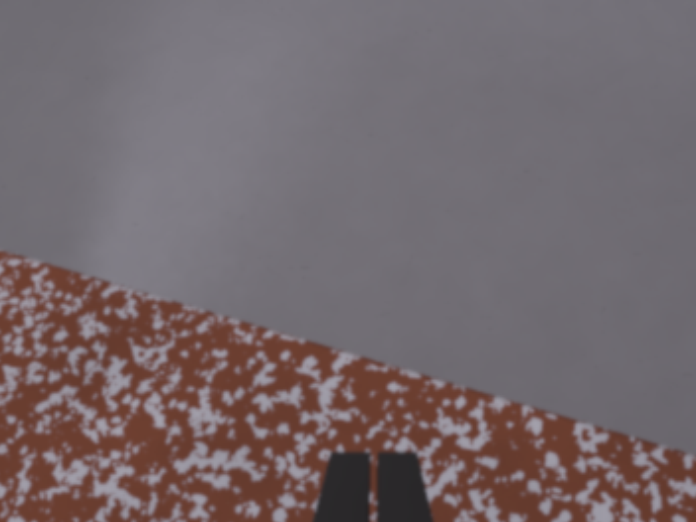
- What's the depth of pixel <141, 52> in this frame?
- about 142.2 cm
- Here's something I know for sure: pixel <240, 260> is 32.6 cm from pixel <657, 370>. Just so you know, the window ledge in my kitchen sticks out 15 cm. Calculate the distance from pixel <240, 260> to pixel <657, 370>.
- 32.6 cm
